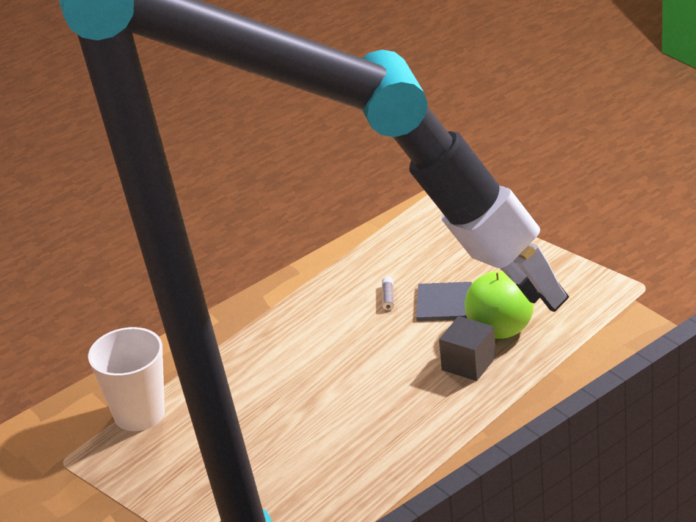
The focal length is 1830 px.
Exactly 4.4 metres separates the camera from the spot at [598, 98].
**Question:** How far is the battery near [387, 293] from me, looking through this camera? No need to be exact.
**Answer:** 2.5 metres

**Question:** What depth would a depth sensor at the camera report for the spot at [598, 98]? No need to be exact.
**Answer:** 4.4 metres

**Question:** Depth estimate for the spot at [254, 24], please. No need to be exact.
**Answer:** 1.7 metres

